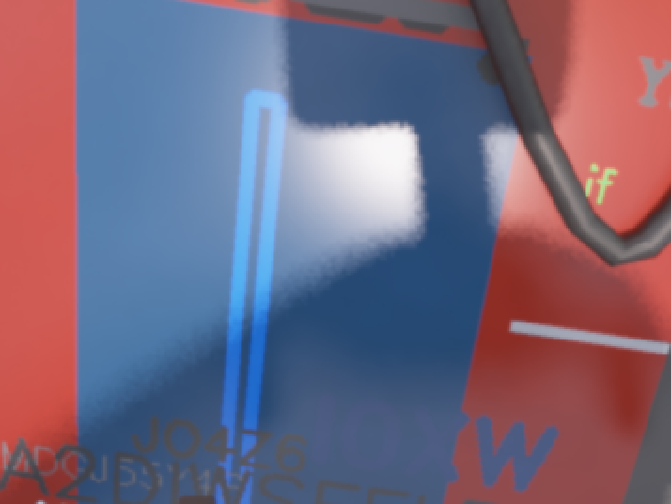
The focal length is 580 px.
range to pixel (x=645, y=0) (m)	0.101
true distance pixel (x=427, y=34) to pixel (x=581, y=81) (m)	0.031
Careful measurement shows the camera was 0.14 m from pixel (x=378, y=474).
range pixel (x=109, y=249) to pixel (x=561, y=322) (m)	0.1
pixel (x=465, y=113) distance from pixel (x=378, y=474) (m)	0.087
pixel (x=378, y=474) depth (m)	0.14
